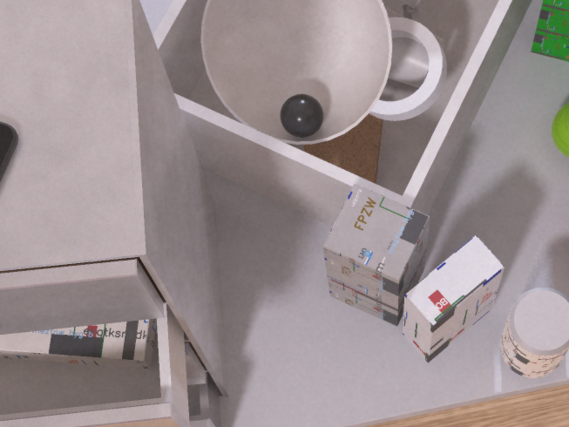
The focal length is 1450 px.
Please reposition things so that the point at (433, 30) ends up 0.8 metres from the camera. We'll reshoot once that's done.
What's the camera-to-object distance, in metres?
Around 1.6 metres.

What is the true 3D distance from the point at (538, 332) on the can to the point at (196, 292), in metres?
Around 0.3 metres, point to point.

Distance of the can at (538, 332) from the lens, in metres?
1.4 metres or so.

